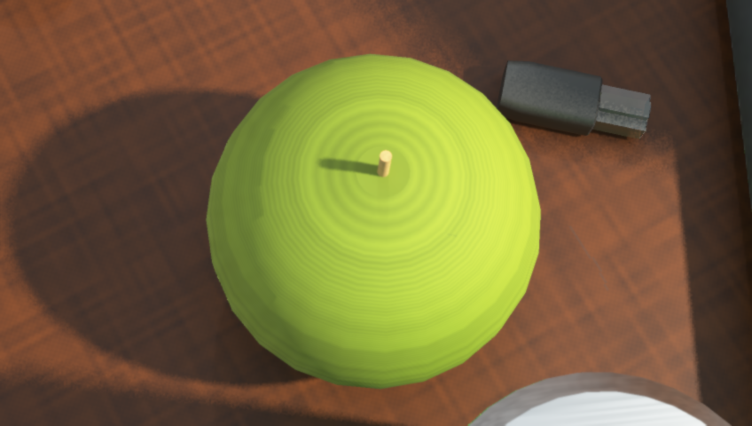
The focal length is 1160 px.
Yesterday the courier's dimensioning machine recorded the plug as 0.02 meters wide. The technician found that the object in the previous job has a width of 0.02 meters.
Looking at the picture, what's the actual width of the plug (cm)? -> 2 cm.
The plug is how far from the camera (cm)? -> About 37.7 cm.
